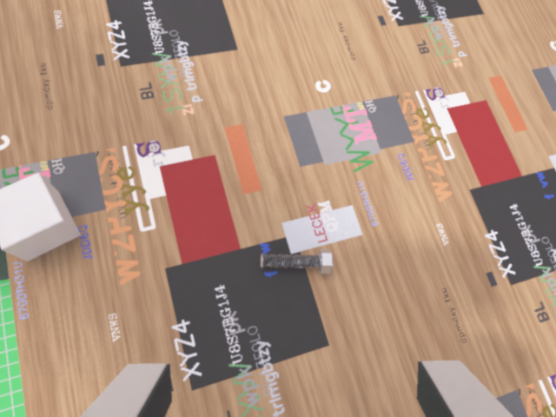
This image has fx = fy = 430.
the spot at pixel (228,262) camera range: 25 centimeters.
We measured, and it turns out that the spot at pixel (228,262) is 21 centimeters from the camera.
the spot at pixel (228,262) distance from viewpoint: 21 centimeters.
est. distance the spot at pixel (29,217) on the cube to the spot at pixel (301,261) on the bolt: 12 centimeters.
